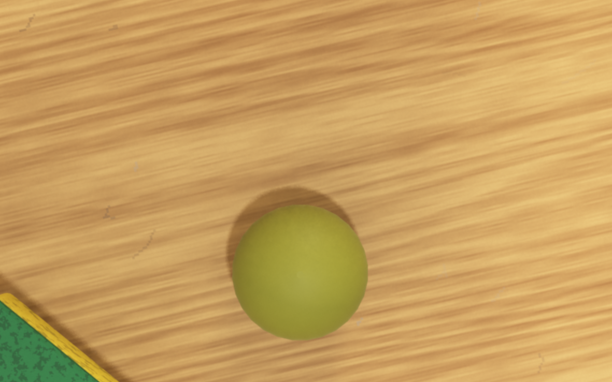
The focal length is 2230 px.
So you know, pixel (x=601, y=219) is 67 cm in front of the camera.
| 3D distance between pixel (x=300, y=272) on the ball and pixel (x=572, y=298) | 9.1 cm |
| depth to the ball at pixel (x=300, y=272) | 63 cm |
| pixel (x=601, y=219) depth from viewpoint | 67 cm |
